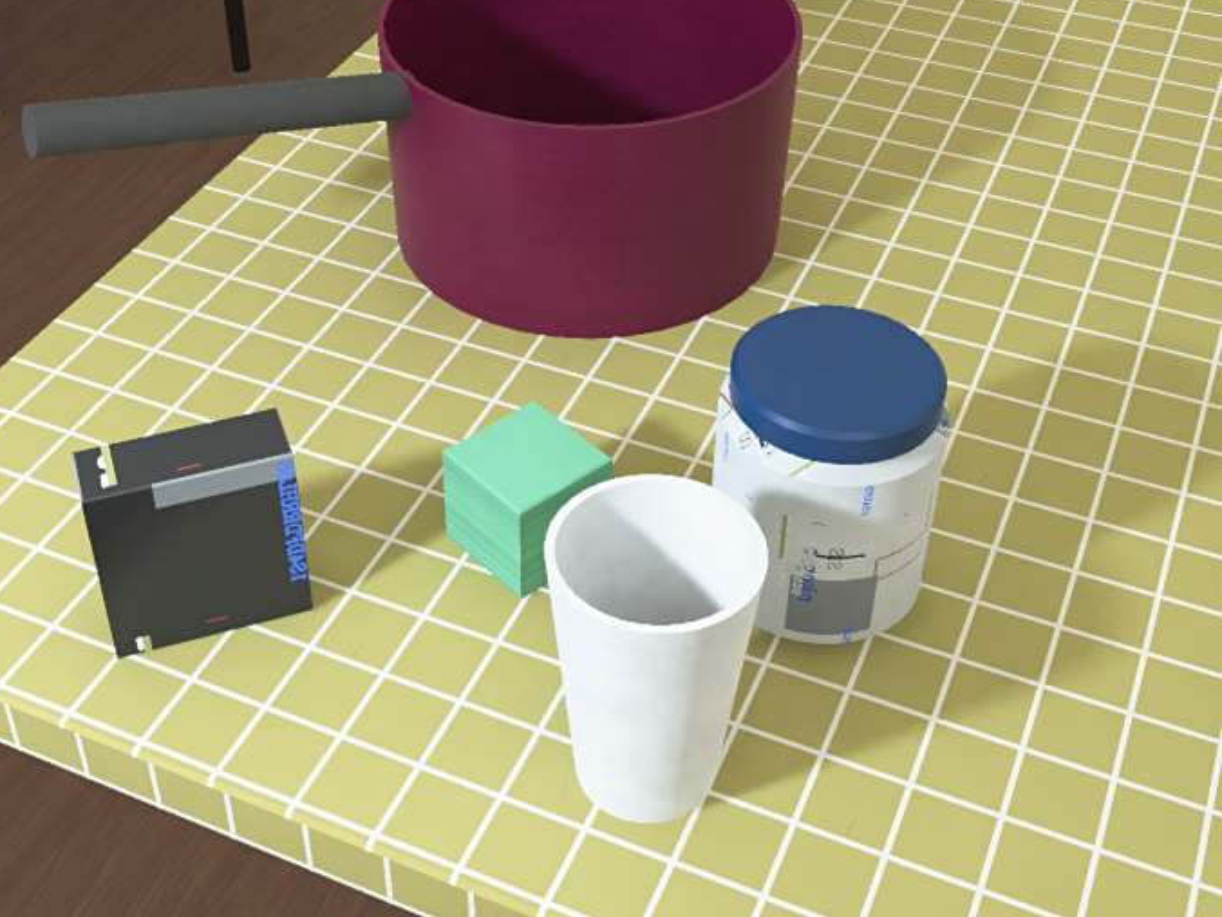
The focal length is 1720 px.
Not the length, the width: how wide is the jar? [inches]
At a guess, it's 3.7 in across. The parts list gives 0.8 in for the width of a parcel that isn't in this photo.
3.1 in.
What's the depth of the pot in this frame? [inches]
29.7 in.
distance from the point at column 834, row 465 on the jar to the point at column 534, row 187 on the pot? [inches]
8.6 in.
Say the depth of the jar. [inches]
23.5 in.
